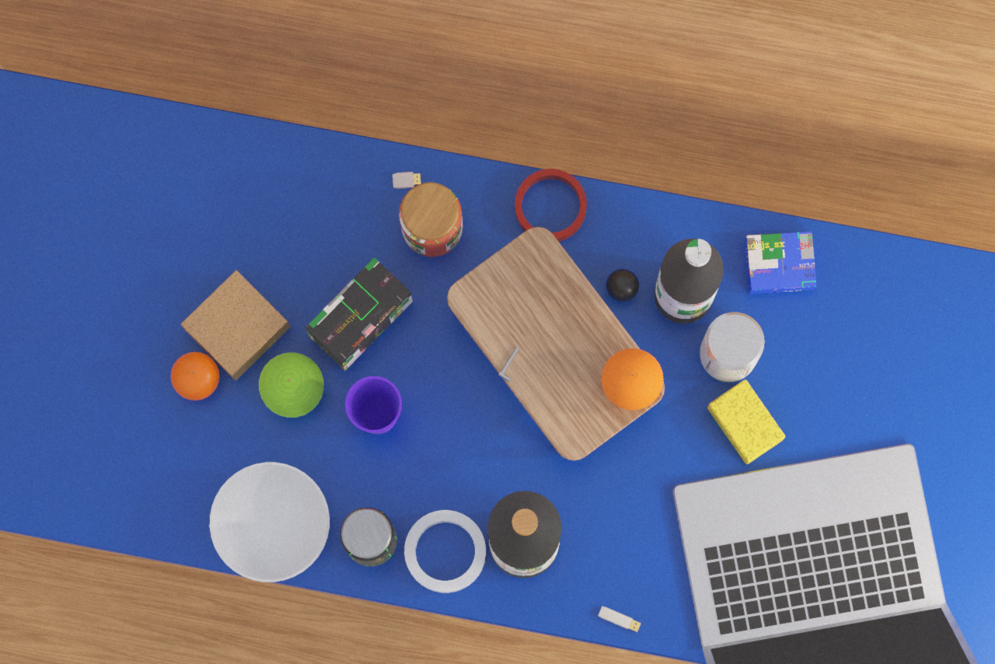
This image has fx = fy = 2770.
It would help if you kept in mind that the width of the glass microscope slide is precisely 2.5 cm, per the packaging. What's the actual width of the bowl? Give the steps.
Depth ≈ 349.6 cm
Edge pixels: (210, 522), (329, 522)
Apparent span = 329 - 210 = 119 px
Real span = depth · apparent span / focal length = 349.6 · 119 / 2770 = 15.0 cm
